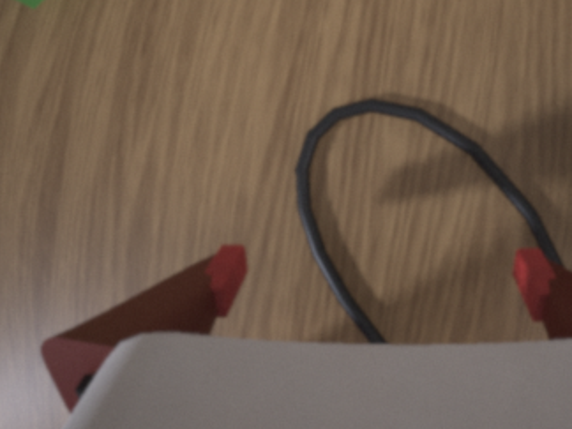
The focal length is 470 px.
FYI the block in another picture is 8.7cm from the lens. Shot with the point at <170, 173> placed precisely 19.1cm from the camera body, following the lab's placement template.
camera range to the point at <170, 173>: 19.1cm
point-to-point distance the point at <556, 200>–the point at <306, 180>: 9.2cm
